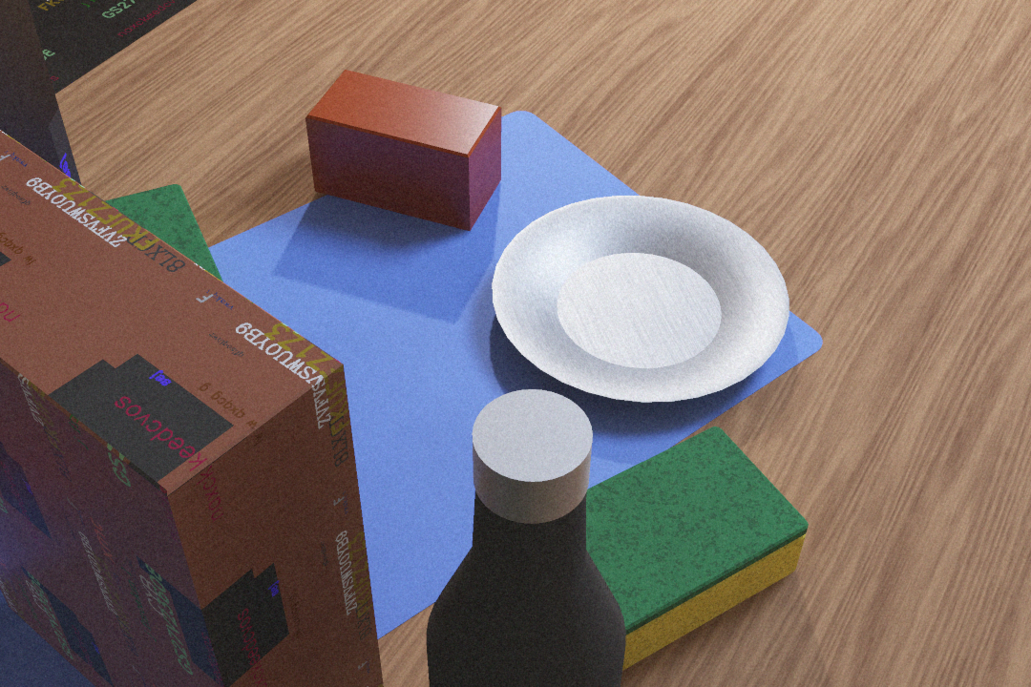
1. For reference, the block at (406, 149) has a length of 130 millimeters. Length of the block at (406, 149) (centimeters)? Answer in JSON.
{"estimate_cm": 13}
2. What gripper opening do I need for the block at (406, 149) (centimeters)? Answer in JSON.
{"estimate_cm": 8.3}
